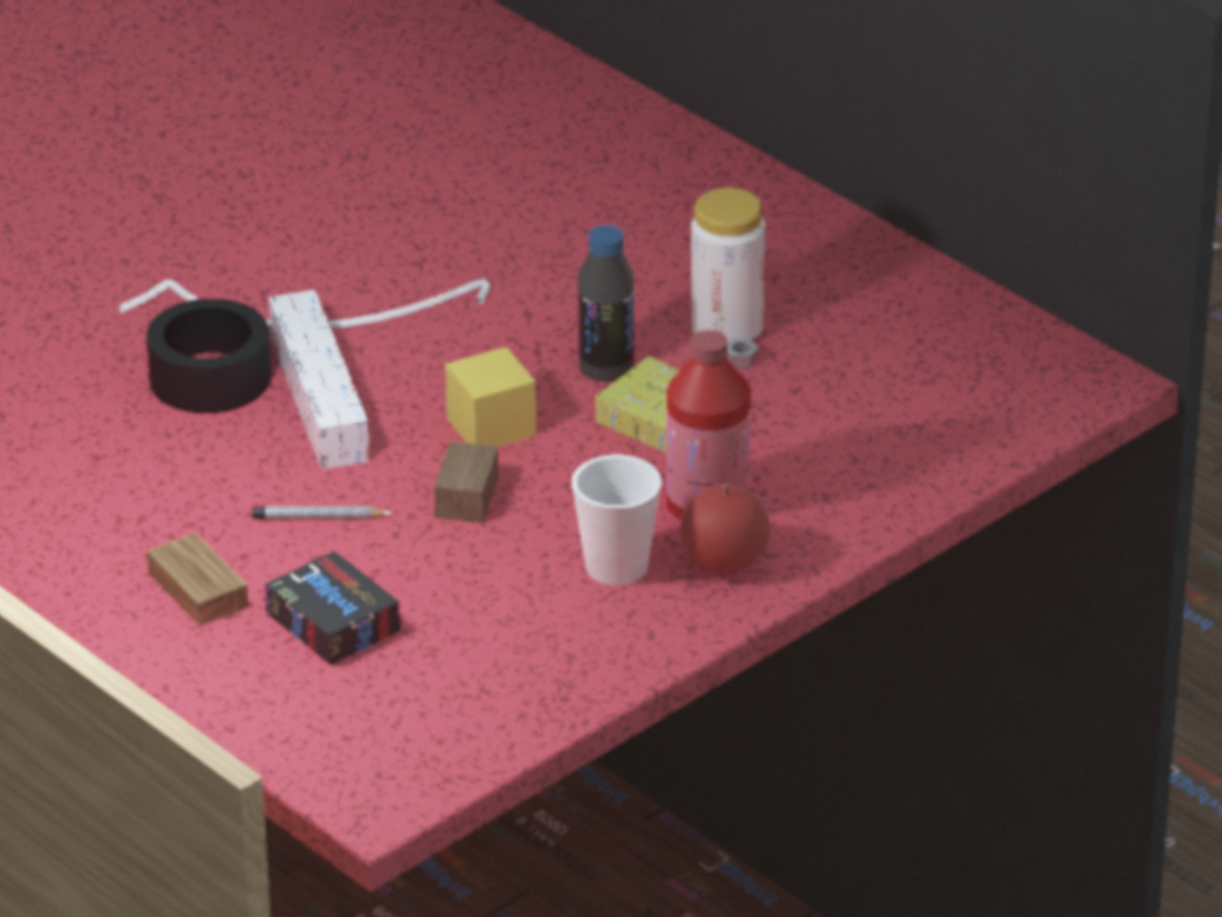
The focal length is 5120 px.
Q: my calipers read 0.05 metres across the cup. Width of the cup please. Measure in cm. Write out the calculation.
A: Actual span ~ 5.0 cm (given)
There's nothing to calculate: the width is 5.0 cm.
